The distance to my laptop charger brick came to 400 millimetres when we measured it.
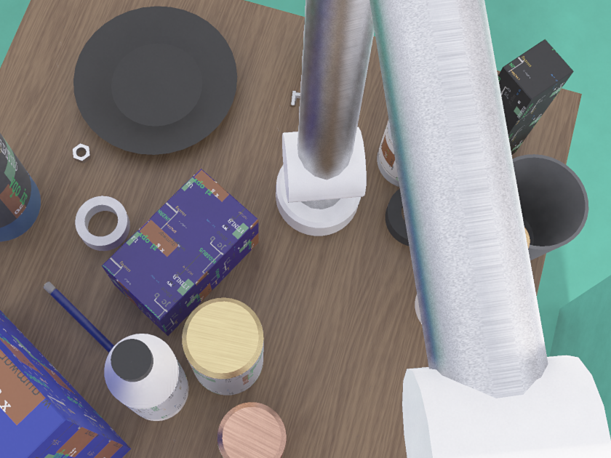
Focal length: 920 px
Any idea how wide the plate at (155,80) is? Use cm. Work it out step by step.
Depth ≈ 93.0 cm
Edge pixels: (73, 80), (236, 80)
Size in the image = 236 - 73 = 163 px
Actual size = depth × size in the image / focal length = 93.0 × 163 / 920 = 16.5 cm
